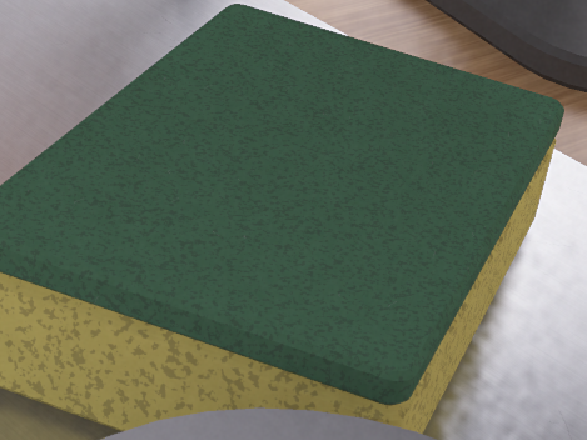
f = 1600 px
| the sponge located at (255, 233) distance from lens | 10 inches |
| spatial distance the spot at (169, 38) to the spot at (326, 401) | 6.7 inches |
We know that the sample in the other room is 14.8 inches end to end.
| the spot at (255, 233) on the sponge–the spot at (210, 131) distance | 1.3 inches |
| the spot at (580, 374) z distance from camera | 11.2 inches |
